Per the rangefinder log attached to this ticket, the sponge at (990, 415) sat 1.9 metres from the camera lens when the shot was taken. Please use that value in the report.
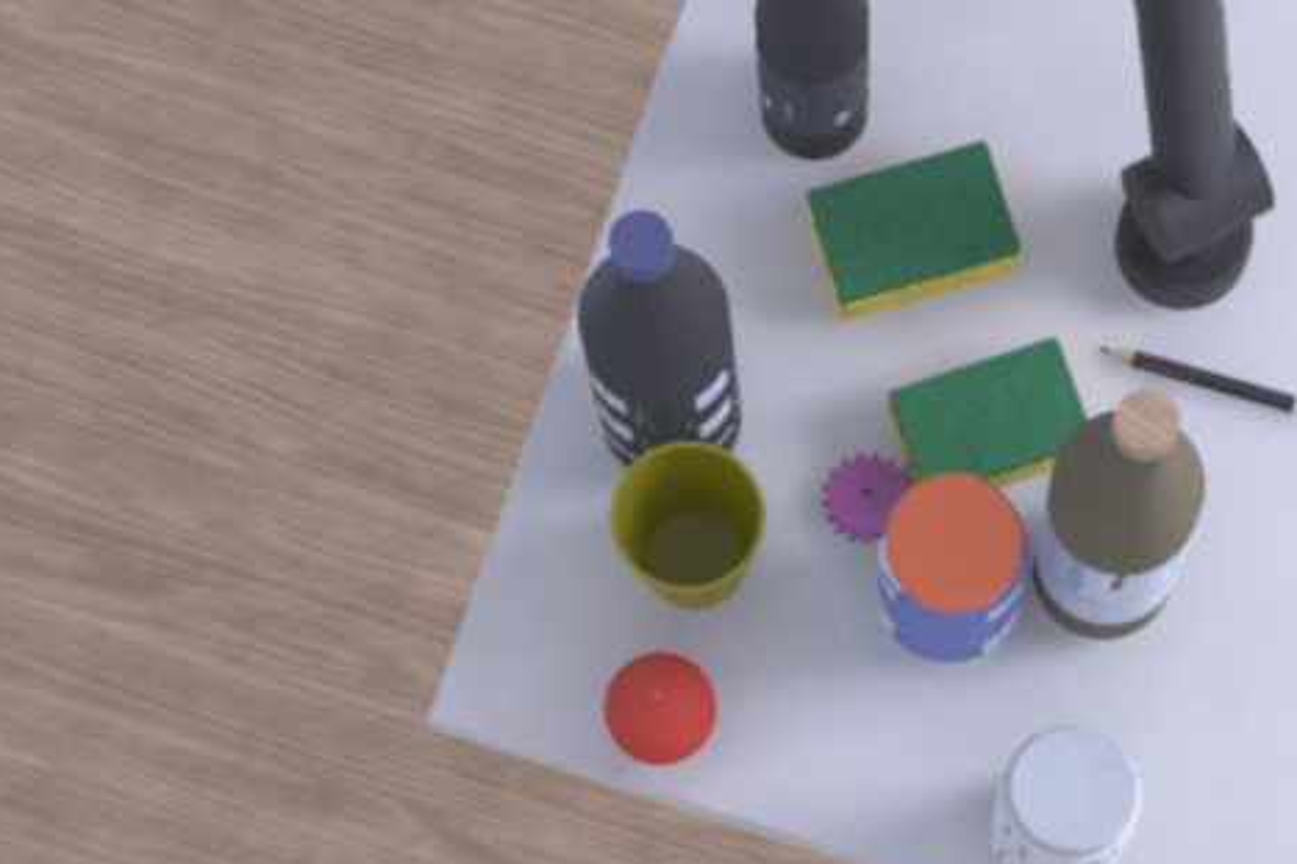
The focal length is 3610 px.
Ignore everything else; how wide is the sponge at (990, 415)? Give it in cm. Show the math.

Depth = 190.0 cm (your figure)
Edges: (971, 364), (1010, 482)
Size in the image = sqrt((1010 - 971)^2 + (482 - 364)^2) = 124 px
True size = depth * size in the image / focal length = 190.0 * 124 / 3610 = 6.5 cm
